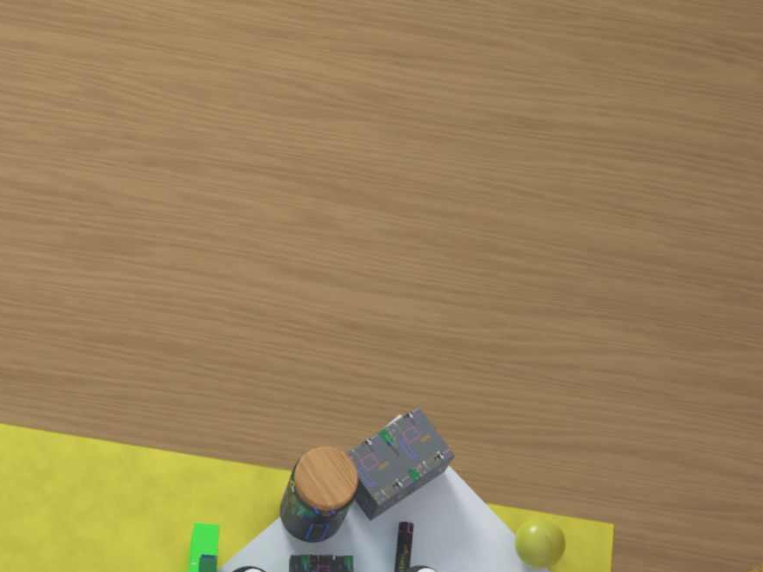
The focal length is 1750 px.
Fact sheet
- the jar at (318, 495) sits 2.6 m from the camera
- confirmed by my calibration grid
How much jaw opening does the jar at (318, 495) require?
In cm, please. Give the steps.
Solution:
Depth ≈ 260.0 cm, as given
Opposite edges: (289, 480), (348, 509)
Apparent size = √((348 − 289)² + (509 − 480)²) = 66 px
Real size = depth × apparent size ÷ focal length = 260.0 × 66 ÷ 1750 = 9.8 cm
